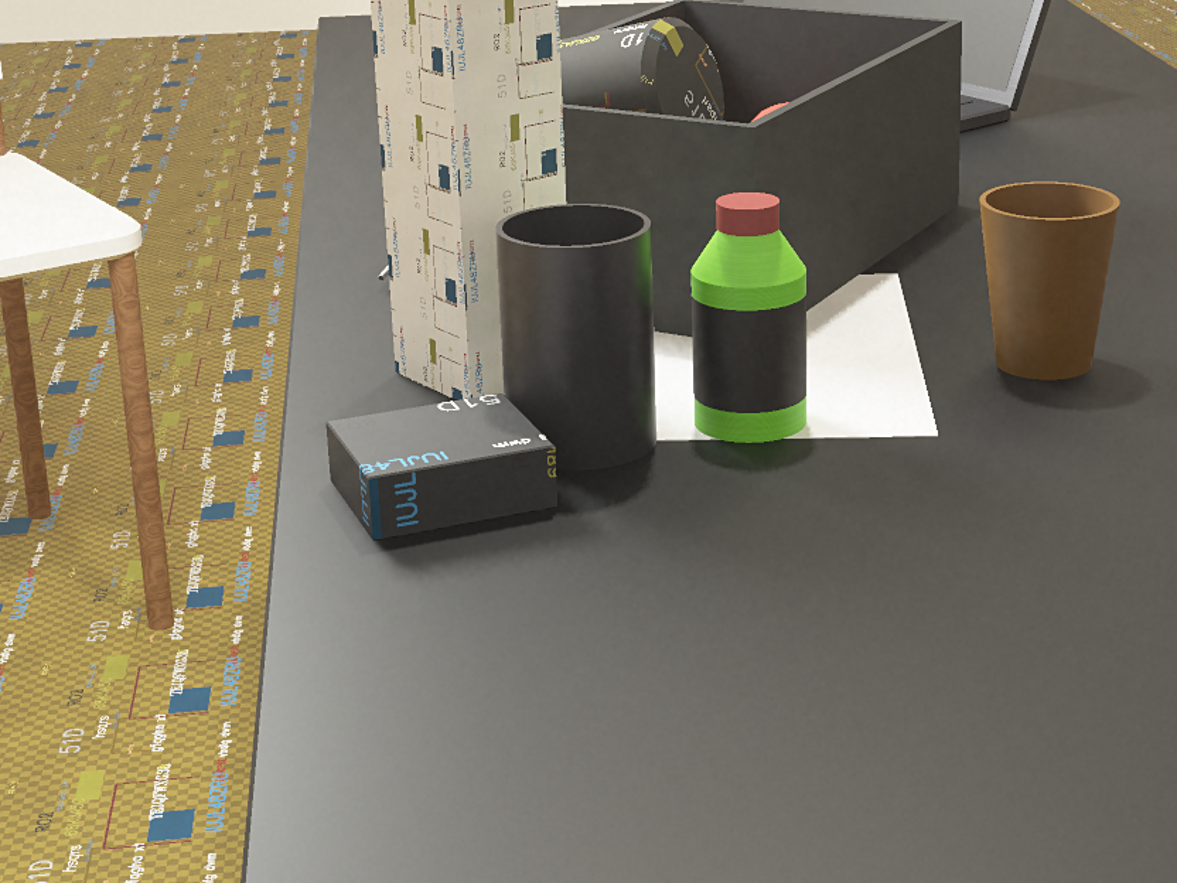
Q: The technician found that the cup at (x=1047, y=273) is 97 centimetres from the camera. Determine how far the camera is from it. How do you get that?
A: Distance from the camera ≈ 97.0 cm, as given
No estimate is needed, so the answer is 97.0 cm.
